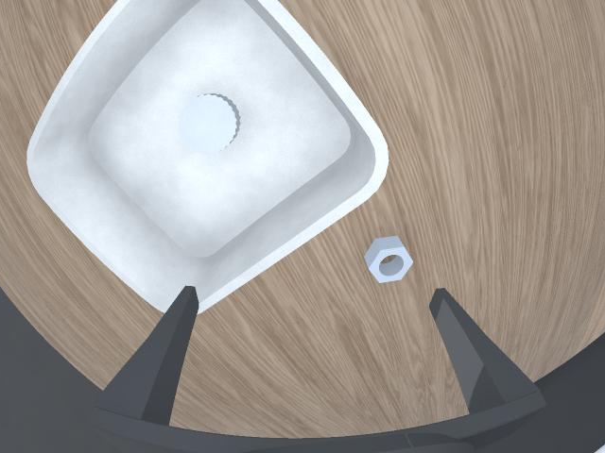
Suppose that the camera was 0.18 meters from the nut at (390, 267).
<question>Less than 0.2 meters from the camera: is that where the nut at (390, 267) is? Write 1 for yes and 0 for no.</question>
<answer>1</answer>
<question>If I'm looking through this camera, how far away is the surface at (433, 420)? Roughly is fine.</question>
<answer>0.34 meters</answer>
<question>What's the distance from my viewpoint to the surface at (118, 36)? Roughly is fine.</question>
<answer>0.08 meters</answer>
